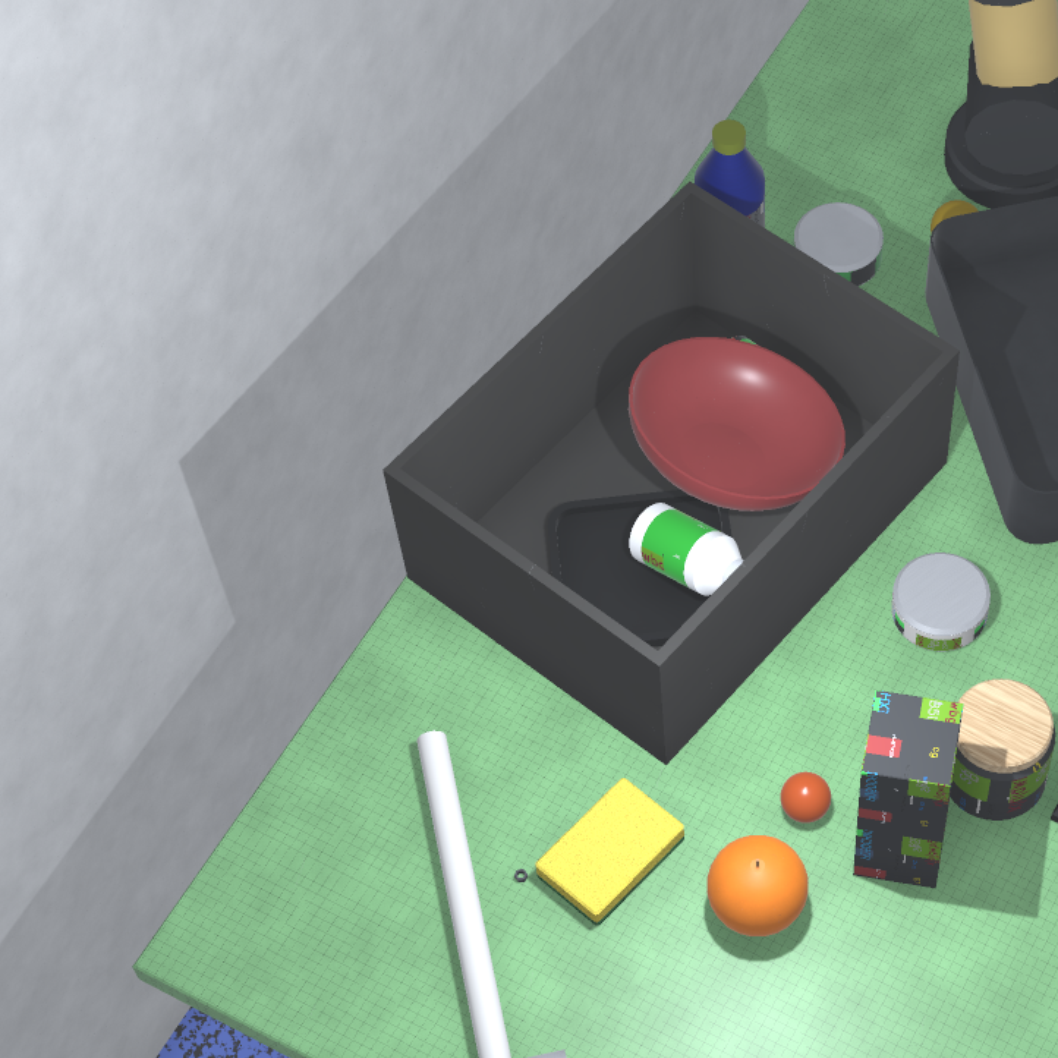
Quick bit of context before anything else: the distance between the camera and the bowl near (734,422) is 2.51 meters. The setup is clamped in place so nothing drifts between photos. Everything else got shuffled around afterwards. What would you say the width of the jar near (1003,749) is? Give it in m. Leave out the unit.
0.09
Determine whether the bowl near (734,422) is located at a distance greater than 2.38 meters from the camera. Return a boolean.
true
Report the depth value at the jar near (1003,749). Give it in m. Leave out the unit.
2.31
